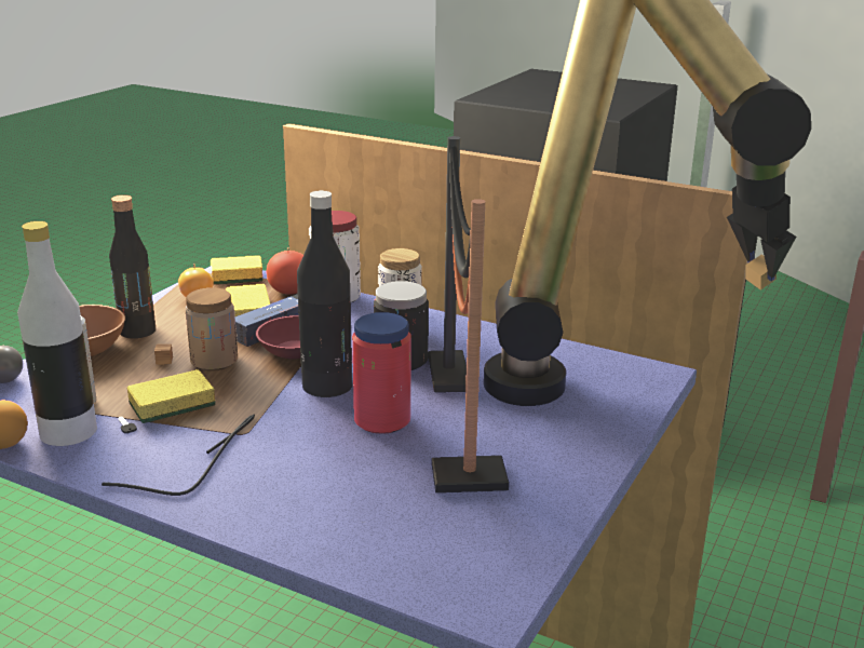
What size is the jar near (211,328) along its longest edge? 0.12 m.
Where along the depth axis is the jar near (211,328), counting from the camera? 1.53 m.
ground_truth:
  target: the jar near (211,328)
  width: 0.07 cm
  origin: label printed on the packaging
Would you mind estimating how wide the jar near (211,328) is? That 0.07 cm doesn't fit this picture. I'd estimate 0.07 m.
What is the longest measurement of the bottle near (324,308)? 0.31 m.
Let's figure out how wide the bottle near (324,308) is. 0.07 m.
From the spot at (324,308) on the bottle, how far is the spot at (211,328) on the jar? 0.21 m.
